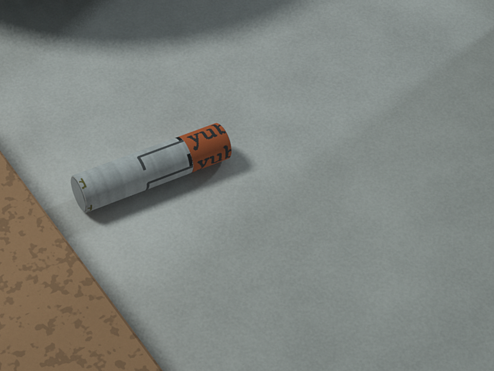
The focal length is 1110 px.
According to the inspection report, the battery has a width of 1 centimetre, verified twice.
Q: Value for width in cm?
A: 1
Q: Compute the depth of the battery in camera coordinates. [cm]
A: 29
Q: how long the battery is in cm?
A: 4.4
